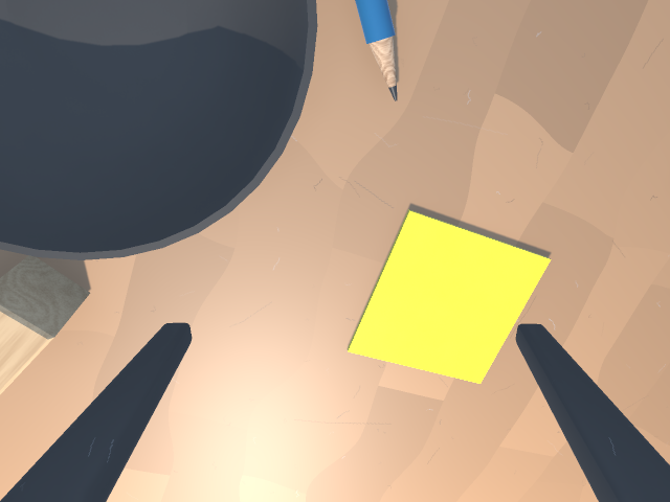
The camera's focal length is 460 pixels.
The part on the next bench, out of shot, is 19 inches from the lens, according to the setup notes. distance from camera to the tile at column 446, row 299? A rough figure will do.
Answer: 10 inches
